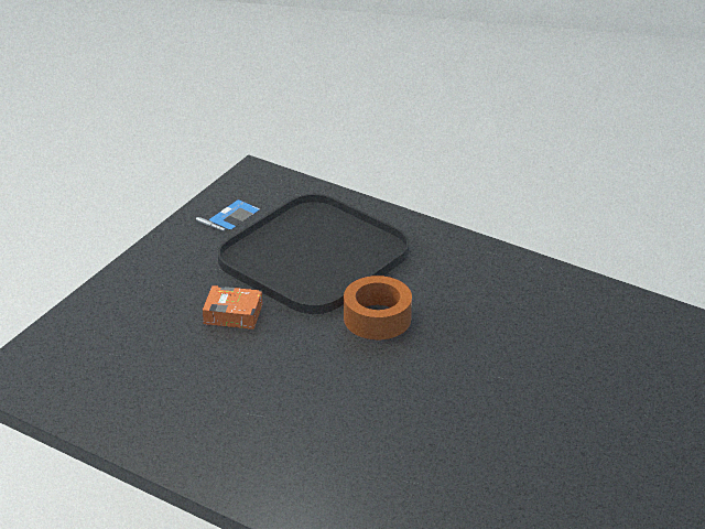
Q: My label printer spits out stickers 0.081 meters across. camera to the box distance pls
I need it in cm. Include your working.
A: True span ≈ 9.3 cm
Edge pixels: (205, 304), (260, 310)
Span in pixels = √((260 - 205)² + (310 - 304)²) = 55 px
Focal length ≈ 1440 px
Distance = focal length · true span / span in pixels = 1440 · 9.3 / 55 = 243.5 cm
